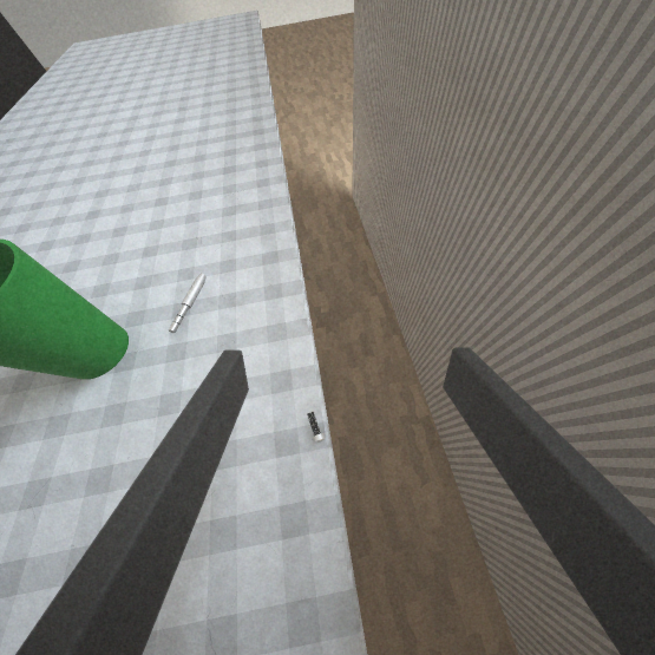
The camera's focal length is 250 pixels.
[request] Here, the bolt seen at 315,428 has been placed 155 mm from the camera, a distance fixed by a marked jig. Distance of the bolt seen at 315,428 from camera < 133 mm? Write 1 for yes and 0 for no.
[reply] 0
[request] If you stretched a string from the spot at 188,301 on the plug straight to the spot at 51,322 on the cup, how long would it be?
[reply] approximately 80 mm
